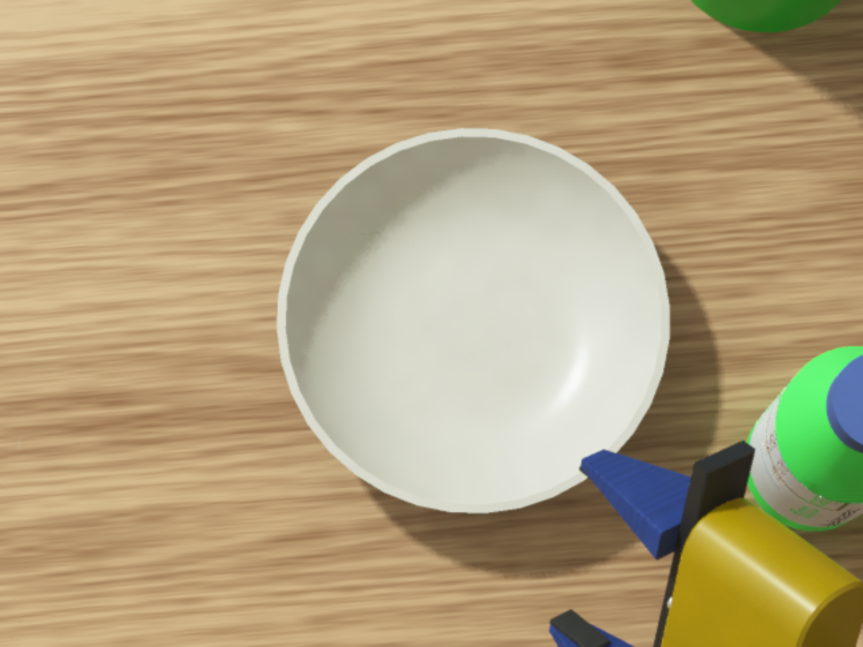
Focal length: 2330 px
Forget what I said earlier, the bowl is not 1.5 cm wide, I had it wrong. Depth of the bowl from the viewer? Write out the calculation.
Real span ≈ 13.6 cm
Edge pixels: (278, 312), (668, 329)
Span in pixels = √((668 − 278)² + (329 − 312)²) = 390 px
Depth = focal length × real span ÷ span in pixels = 2330 × 13.6 ÷ 390 = 81.3 cm
